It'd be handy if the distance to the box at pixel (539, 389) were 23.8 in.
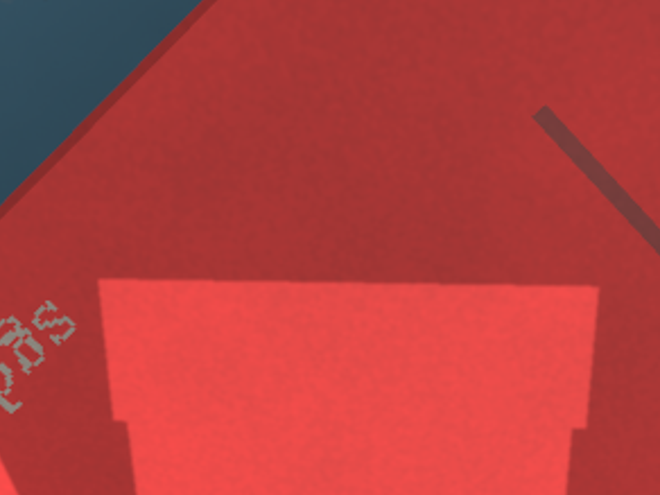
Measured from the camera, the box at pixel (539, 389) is 4.3 in away.
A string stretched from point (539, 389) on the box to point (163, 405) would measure 1.3 in.
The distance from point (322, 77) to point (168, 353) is 1.1 in.
